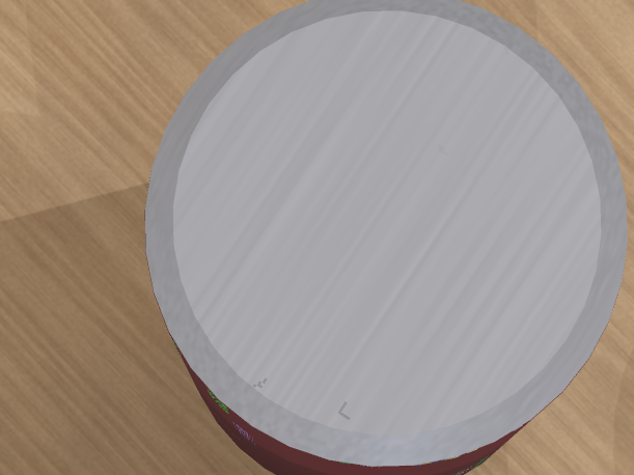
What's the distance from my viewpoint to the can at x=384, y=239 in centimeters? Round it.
39
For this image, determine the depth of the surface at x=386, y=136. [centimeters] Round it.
39
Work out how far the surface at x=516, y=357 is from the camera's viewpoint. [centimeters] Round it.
38
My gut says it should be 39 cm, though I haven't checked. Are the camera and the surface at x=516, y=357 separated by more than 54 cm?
No.
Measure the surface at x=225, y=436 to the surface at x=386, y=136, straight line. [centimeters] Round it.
13
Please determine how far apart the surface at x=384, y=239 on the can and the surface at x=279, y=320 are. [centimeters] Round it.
2
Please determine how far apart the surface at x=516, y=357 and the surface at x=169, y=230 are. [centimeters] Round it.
5
